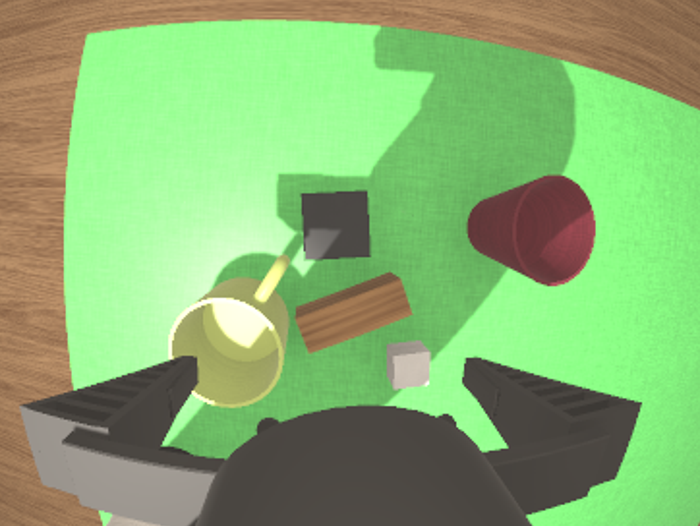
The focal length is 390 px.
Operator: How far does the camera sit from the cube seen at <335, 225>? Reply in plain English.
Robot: The range from the camera to the cube seen at <335, 225> is 29 cm.
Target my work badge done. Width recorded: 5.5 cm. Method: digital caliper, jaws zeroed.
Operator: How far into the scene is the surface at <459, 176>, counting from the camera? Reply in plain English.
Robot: The scene depth at the surface at <459, 176> is 34.9 cm.
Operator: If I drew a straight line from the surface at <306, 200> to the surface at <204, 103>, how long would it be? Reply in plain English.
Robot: Measured point to point, the surface at <306, 200> and the surface at <204, 103> are 14.3 cm apart.
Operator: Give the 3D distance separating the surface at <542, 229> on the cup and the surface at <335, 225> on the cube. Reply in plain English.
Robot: The direct distance between the surface at <542, 229> on the cup and the surface at <335, 225> on the cube works out to 18.6 cm.
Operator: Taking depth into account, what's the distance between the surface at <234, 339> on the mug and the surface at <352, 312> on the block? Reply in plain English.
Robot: As the crow flies, the surface at <234, 339> on the mug to the surface at <352, 312> on the block is 11.5 cm.
